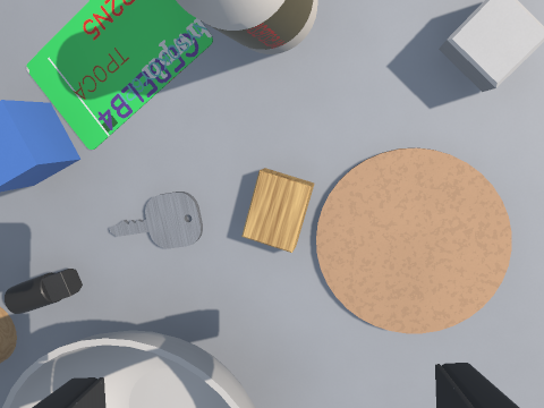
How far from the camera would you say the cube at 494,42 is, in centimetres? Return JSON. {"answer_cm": 17.1}
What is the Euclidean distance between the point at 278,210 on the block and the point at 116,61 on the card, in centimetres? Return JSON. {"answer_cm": 10.8}
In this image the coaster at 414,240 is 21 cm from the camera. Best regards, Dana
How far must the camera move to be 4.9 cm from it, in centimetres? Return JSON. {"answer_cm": 16.1}
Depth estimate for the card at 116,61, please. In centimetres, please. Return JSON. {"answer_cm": 23}
